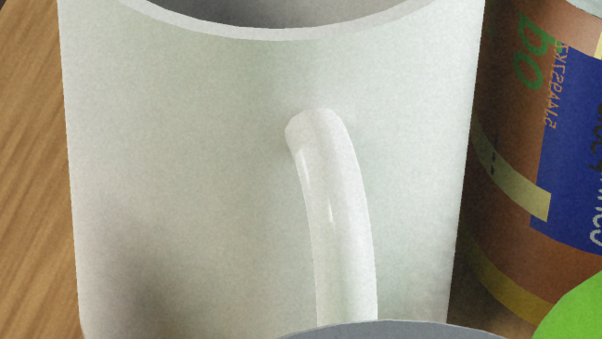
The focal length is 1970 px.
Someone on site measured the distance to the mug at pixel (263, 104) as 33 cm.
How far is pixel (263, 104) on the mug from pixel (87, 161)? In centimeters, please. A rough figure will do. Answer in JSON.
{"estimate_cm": 5}
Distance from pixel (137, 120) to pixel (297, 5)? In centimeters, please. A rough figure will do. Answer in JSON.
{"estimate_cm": 8}
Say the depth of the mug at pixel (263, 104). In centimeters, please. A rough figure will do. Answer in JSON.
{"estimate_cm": 33}
